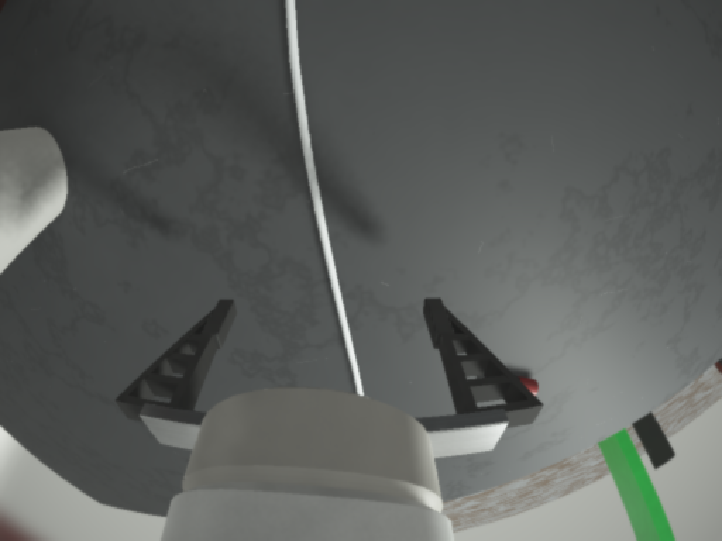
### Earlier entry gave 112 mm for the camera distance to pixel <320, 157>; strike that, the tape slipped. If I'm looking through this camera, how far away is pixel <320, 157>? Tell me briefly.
Roughly 136 mm.

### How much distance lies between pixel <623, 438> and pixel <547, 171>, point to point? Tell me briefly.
It's about 1664 mm.

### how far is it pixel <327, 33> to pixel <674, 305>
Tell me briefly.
About 315 mm, straight-line.

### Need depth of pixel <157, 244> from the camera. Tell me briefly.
157 mm or so.

